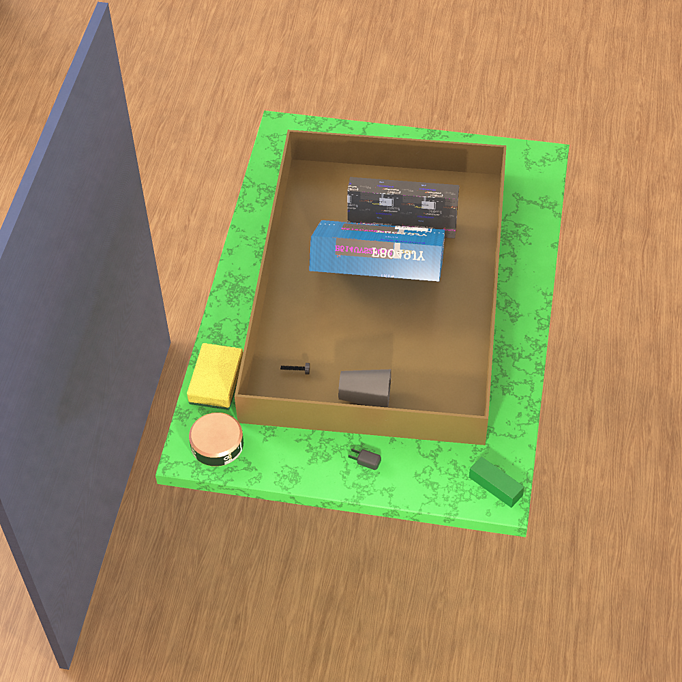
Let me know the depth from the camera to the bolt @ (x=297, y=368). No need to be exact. 2.3 metres
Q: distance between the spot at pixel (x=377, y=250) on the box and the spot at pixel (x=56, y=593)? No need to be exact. 1 metre
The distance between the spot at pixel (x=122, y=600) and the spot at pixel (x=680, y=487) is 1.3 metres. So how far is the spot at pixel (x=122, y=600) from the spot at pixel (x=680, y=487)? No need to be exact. 1.3 metres
